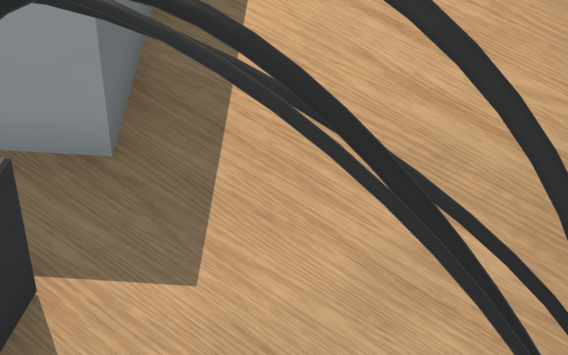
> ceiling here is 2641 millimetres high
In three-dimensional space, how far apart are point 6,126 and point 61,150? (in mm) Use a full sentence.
The segment joining point 6,126 and point 61,150 has a length of 37 millimetres.
